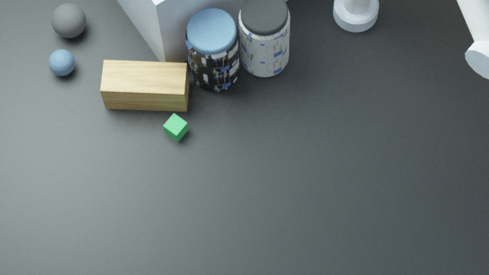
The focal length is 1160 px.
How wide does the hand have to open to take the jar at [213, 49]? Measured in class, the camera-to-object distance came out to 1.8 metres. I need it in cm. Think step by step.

Depth ≈ 180.0 cm (as stated)
Edges: (187, 51), (239, 48)
Span in the image = √((239 − 187)² + (51 − 48)²) = 52 px
Physical span = depth × span in the image ÷ focal length = 180.0 × 52 ÷ 1160 = 8.1 cm
